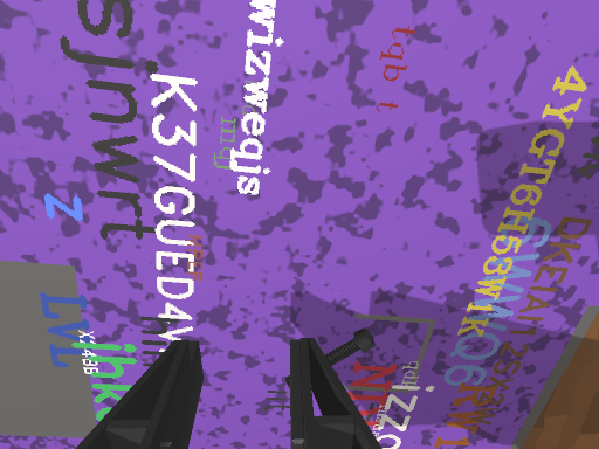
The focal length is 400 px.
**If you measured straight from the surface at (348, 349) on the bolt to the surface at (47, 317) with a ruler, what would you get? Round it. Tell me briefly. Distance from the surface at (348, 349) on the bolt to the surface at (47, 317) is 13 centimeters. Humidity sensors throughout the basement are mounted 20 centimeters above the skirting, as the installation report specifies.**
Using the given value, 13 centimeters.

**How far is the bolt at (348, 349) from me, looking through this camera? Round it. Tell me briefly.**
18 centimeters from the camera.

